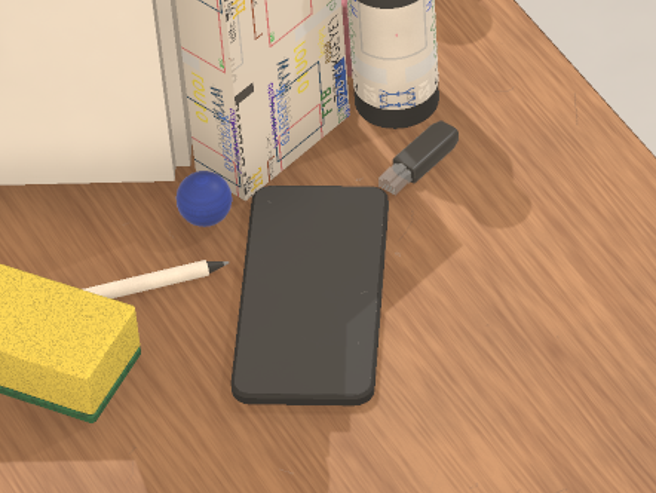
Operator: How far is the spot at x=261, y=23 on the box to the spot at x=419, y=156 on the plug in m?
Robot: 0.13 metres
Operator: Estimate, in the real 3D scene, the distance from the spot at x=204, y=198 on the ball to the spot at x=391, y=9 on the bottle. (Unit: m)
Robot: 0.14 metres
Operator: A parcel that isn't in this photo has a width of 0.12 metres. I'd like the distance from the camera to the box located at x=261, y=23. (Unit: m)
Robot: 1.95 metres
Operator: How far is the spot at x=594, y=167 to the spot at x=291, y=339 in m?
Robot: 0.21 metres
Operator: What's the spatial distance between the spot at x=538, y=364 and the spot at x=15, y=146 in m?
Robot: 0.32 metres
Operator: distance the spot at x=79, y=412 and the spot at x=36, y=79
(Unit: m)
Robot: 0.19 metres
